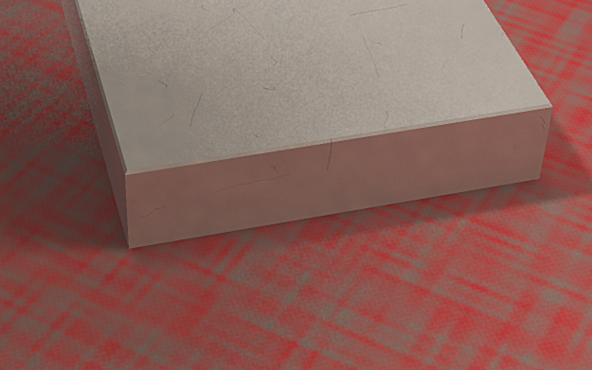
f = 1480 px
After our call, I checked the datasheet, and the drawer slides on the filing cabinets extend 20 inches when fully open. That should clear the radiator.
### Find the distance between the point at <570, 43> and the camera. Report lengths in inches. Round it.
About 20 inches.

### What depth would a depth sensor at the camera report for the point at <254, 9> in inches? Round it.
About 18 inches.

